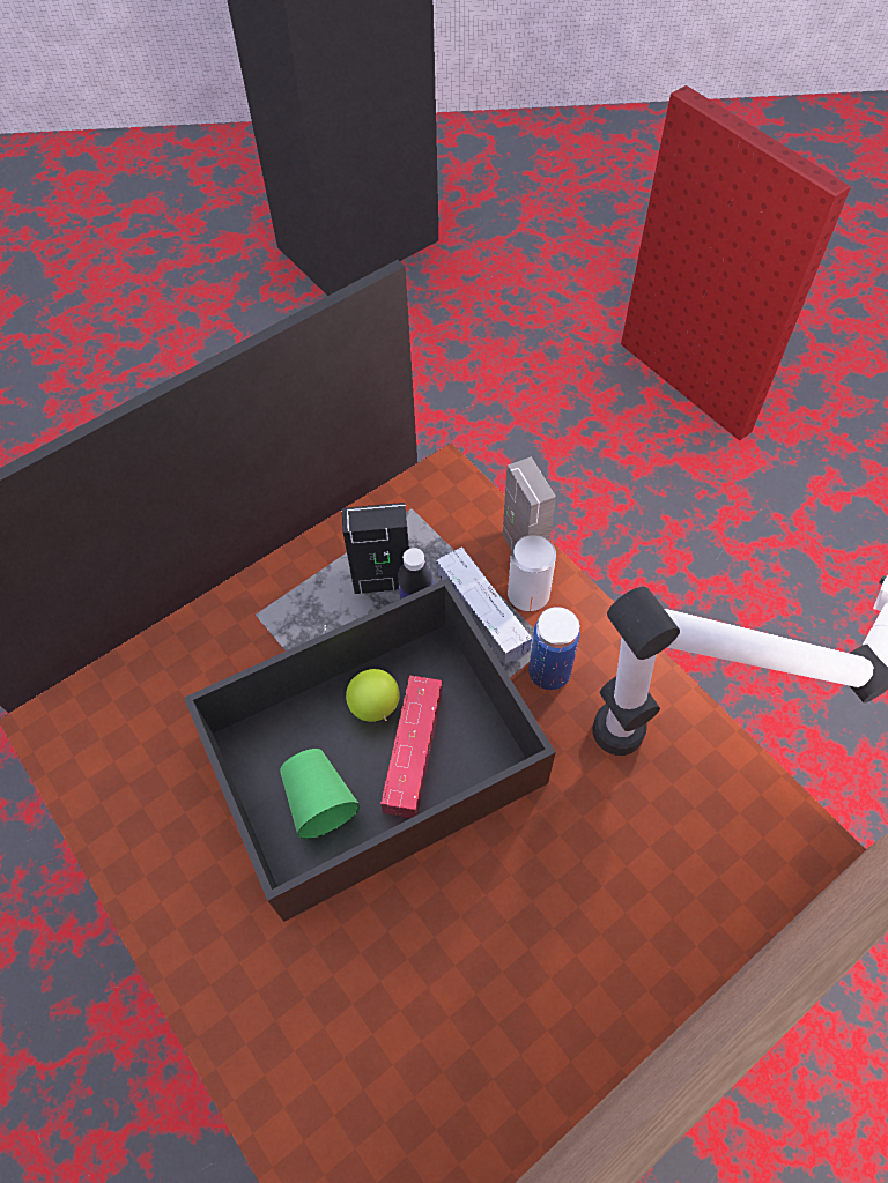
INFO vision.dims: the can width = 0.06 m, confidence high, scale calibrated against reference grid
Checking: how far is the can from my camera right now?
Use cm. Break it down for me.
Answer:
Real size = 6.0 cm, as given
Opposite edges: (510, 571), (552, 574)
Size in the image = sqrt((552 - 510)^2 + (574 - 571)^2) = 42 px
Focal length ≈ 930 px
Distance from the camera = focal length * real size / size in the image = 930 * 6.0 / 42 = 132.9 cm
